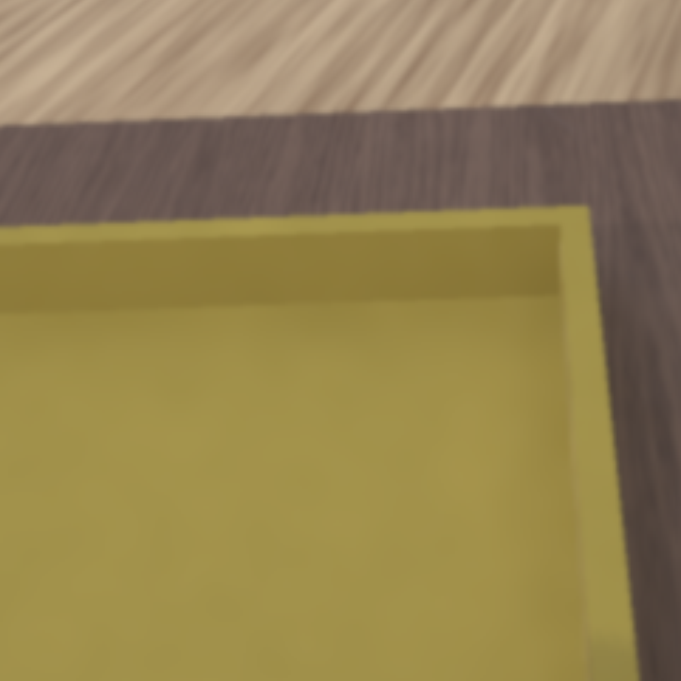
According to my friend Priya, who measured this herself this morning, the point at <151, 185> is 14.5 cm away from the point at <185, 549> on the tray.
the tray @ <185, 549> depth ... 21.1 cm
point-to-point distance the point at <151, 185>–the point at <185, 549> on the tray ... 14.5 cm
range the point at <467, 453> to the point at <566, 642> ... 5.1 cm
